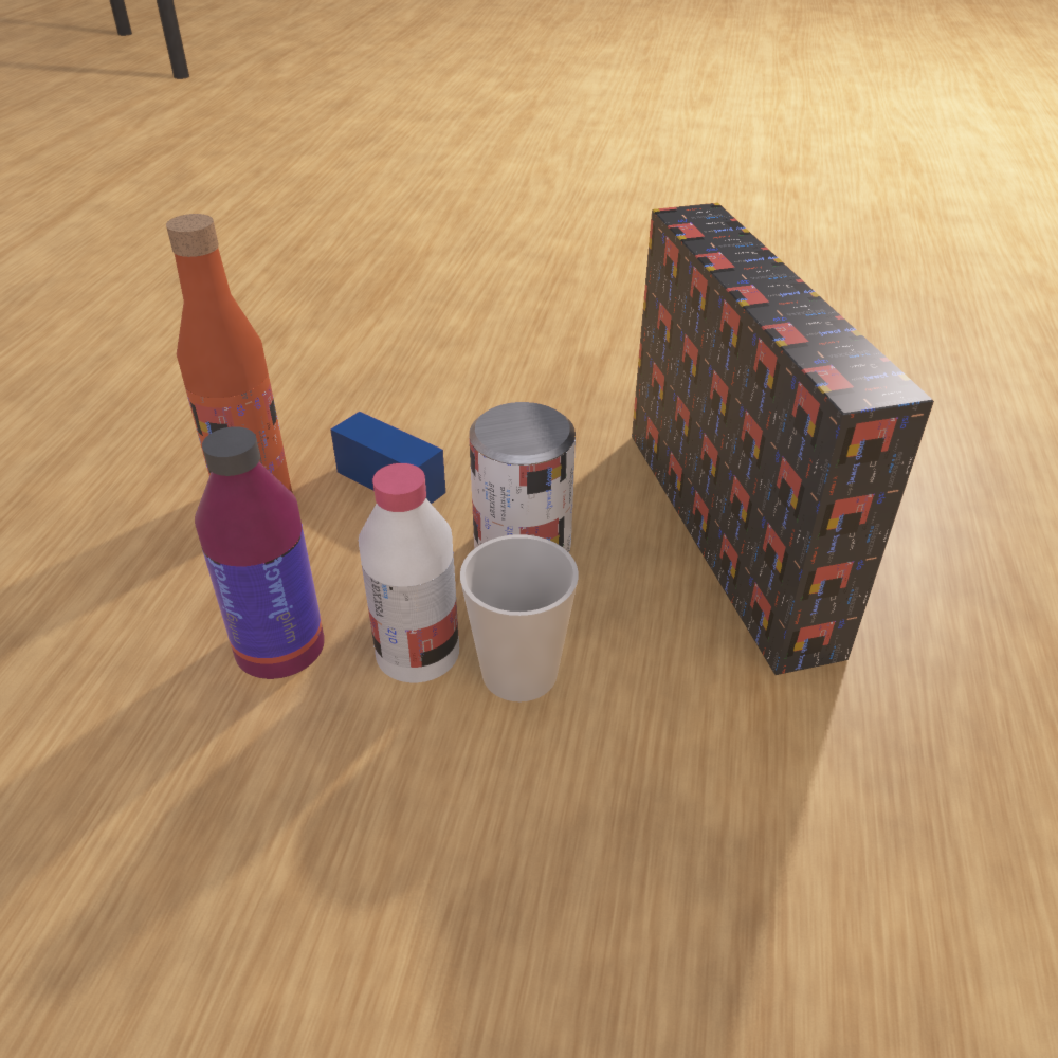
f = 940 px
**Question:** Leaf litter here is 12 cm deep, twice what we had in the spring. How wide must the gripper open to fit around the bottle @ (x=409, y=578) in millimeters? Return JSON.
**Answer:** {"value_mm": 55}

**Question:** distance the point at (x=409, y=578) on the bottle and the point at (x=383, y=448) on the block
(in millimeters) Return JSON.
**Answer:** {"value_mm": 214}

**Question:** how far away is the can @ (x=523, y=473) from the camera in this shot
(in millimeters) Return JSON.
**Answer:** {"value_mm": 628}

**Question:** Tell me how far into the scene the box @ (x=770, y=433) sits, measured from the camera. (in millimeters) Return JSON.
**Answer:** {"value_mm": 571}

